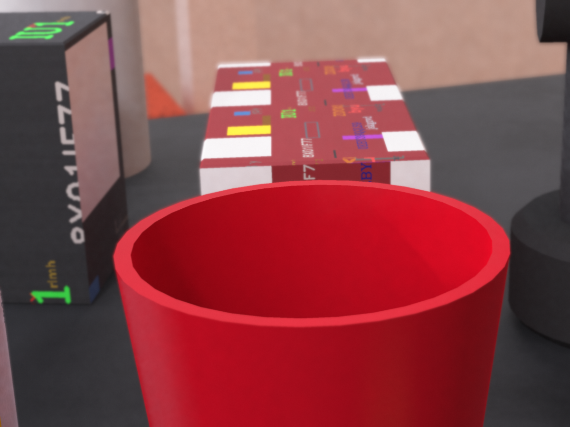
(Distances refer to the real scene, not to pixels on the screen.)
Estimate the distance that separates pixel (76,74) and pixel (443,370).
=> Roughly 23.9 cm in a straight line.
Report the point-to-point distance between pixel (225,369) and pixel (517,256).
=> 21.3 cm or so.
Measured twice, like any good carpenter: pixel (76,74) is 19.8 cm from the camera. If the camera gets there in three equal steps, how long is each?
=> That comes to 6.6 cm.
